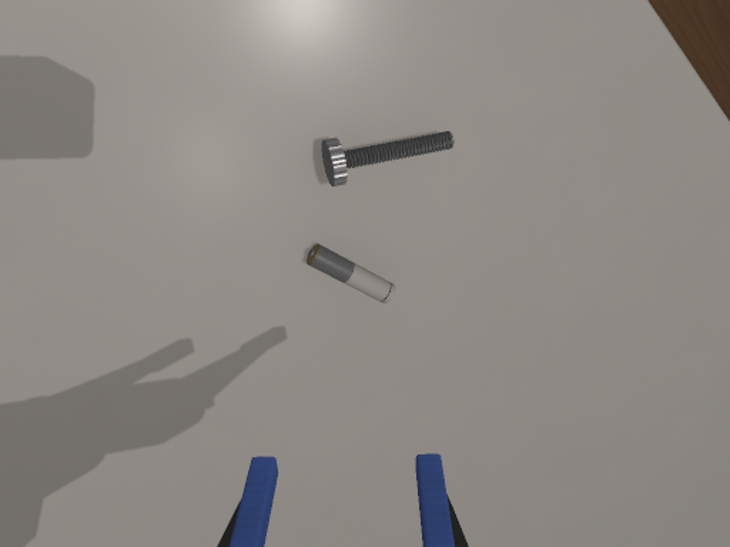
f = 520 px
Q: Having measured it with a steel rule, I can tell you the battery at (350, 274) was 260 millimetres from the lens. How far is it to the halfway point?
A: Going by the figure you gave, it's 130 millimetres.
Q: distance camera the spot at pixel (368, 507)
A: The spot at pixel (368, 507) is at a depth of 343 millimetres.
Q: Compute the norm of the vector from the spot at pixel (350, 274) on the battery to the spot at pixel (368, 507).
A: The spot at pixel (350, 274) on the battery and the spot at pixel (368, 507) are 177 millimetres apart.
